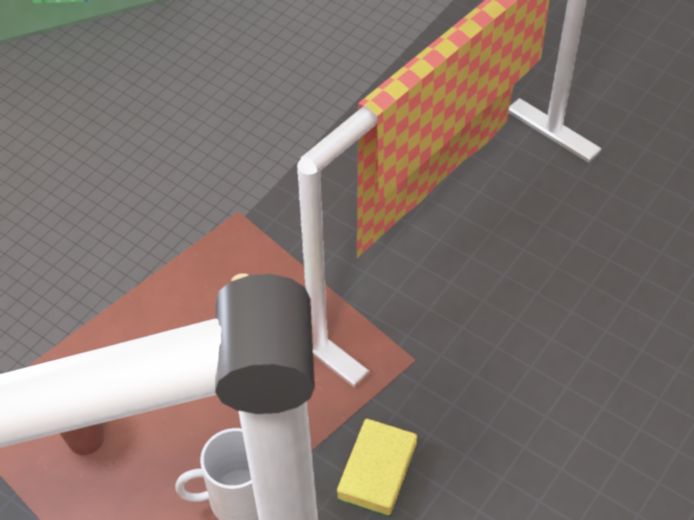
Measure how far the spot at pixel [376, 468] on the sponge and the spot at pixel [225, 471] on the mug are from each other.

19.5 cm.

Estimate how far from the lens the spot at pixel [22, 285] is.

284.5 cm.

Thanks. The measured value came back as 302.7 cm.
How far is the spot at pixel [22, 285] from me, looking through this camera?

302.7 cm.

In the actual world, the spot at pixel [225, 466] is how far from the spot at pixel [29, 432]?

62.9 cm.

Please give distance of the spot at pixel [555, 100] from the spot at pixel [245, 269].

56.8 cm.

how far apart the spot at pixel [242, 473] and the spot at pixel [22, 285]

148.6 cm.

